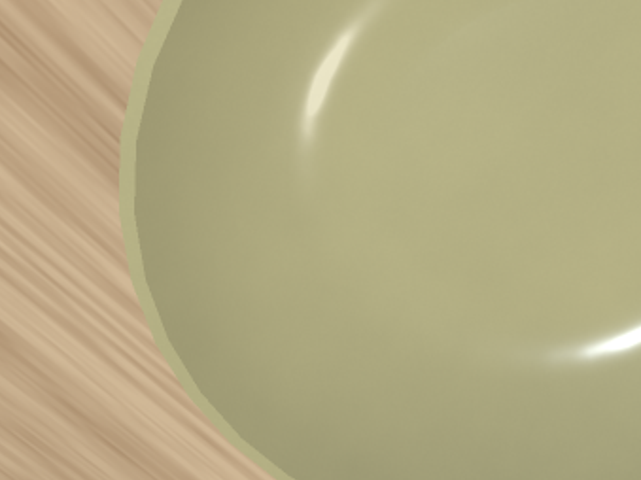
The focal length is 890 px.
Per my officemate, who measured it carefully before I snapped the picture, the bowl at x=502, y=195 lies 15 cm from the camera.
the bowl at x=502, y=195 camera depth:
15 cm
